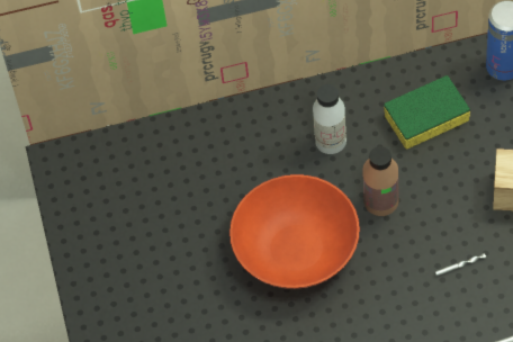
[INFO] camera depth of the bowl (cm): 276
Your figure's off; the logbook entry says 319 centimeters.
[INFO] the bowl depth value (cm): 319
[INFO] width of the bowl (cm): 20
